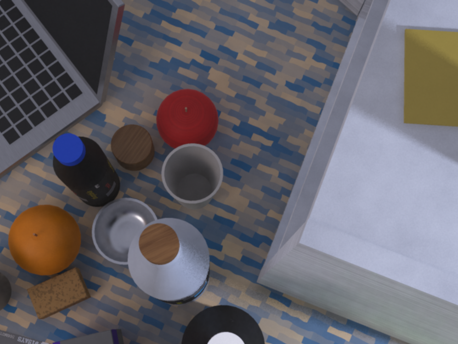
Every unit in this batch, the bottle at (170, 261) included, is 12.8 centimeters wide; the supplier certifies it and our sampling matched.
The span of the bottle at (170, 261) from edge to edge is 12.8 centimeters.
